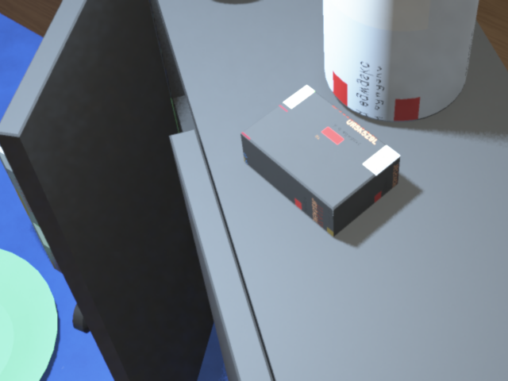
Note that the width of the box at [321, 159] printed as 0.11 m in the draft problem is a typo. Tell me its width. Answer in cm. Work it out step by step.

Distance ≈ 42.9 cm
Edges: (268, 113), (374, 202)
Apparent size = sqrt((374 - 268)^2 + (202 - 113)^2) = 138 px
Focal length ≈ 900 px
Actual size = distance * apparent size / focal length = 42.9 * 138 / 900 = 6.6 cm
